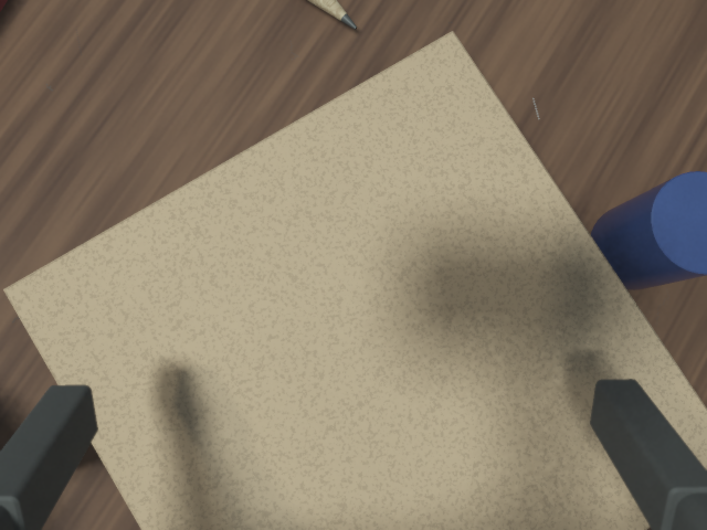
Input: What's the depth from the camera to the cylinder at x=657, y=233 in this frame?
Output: 19 centimeters
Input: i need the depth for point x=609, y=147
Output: 23.9 centimeters
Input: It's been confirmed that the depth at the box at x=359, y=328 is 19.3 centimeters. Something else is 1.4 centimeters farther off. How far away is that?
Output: 20.7 centimeters
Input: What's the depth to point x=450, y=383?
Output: 19.2 centimeters
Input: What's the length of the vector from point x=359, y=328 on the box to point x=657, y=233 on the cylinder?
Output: 8.9 centimeters
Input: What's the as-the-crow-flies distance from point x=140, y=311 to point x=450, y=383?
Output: 9 centimeters
